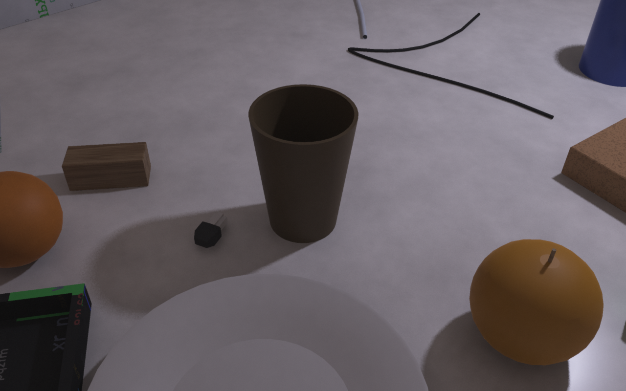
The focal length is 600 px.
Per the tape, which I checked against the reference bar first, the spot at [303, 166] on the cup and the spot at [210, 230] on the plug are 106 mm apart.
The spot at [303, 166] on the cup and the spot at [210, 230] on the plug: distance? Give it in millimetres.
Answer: 106 mm
